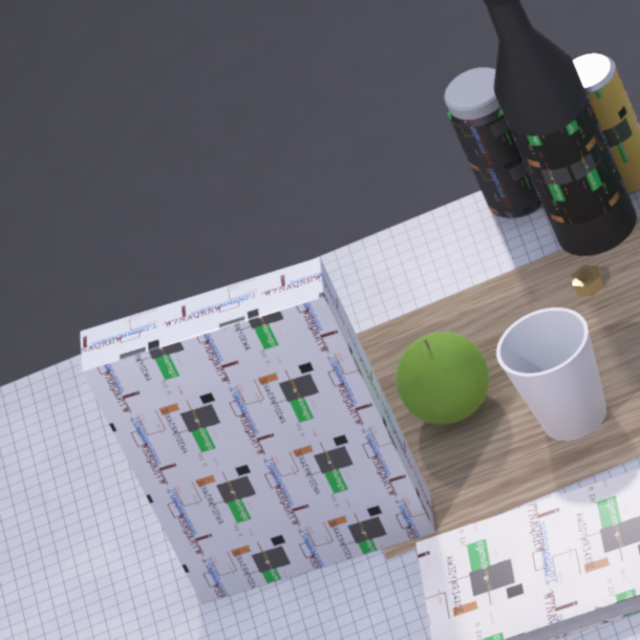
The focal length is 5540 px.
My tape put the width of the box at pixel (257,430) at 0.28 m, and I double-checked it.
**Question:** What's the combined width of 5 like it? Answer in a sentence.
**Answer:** Going by the figure you gave, it's 1.4 m.

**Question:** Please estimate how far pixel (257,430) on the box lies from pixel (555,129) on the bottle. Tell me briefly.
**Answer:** 0.52 m

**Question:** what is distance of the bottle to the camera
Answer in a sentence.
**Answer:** The depth is 6.14 m.

